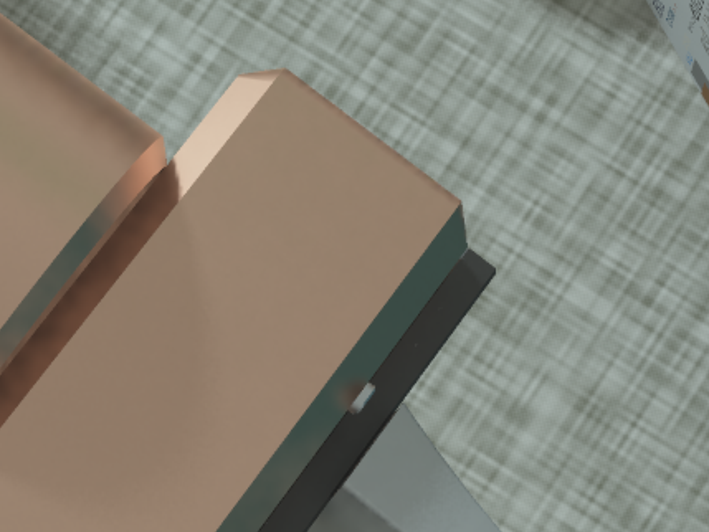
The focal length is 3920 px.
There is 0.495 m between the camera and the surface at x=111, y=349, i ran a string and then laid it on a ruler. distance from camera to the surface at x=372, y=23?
0.901 m.
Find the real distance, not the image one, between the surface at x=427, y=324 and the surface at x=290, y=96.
0.036 m.
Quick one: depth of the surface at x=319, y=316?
0.505 m.
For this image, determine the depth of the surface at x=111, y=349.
0.495 m.
